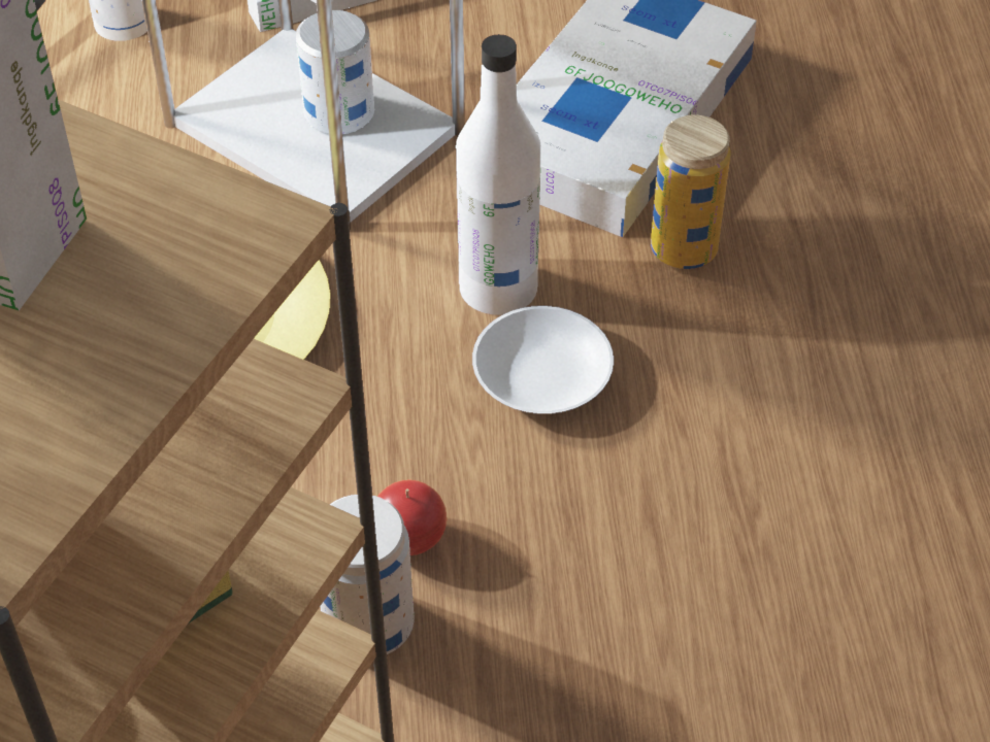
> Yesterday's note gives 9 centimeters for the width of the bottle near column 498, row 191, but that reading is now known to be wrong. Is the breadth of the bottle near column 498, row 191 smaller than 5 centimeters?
no
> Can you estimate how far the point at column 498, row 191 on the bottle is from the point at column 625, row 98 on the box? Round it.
approximately 30 centimeters
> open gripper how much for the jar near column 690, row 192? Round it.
approximately 6 centimeters
